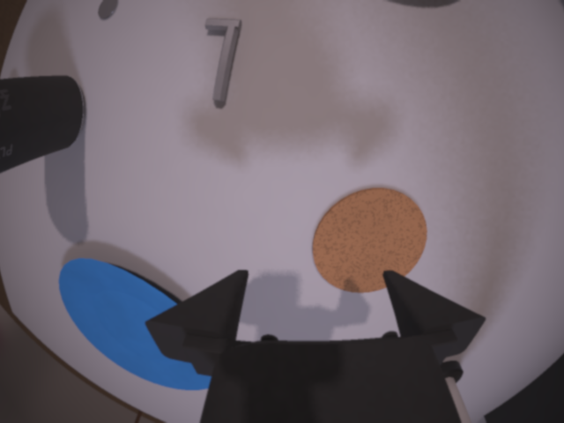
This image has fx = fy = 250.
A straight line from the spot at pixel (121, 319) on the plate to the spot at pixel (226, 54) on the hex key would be 302 millimetres long.
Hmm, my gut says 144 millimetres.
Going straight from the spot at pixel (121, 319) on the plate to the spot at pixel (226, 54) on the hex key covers 302 millimetres.
